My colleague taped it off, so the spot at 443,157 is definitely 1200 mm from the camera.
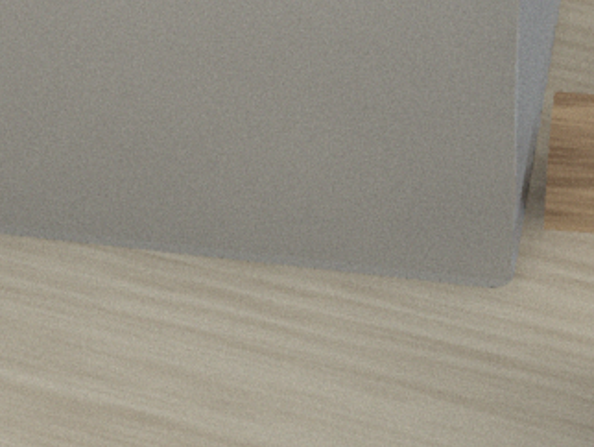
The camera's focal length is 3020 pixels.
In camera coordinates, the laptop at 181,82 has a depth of 1186 mm.
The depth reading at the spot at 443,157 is 1200 mm.
